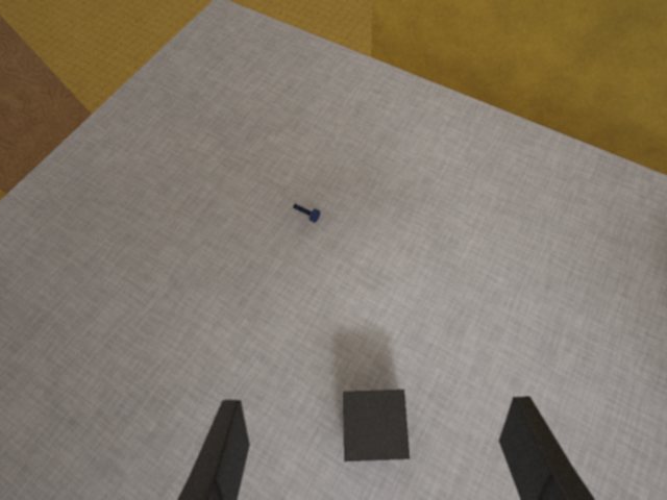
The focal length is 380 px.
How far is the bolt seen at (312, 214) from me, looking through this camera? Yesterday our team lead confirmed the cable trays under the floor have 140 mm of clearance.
Approx. 267 mm.

